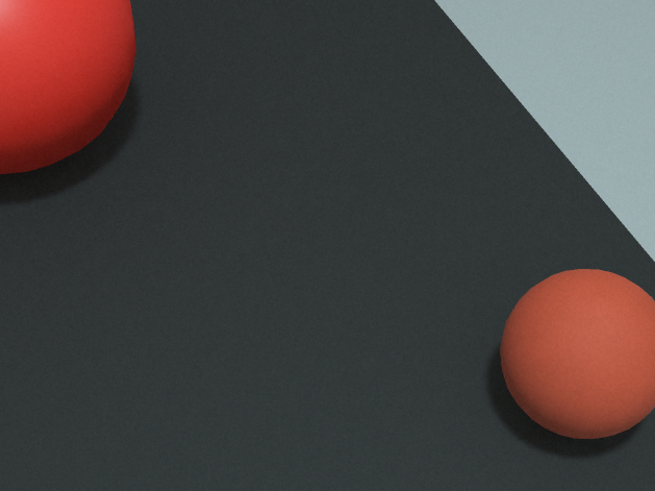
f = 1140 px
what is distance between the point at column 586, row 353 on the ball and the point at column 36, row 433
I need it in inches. around 5.2 inches
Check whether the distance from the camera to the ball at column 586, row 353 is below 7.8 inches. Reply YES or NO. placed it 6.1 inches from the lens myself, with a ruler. YES
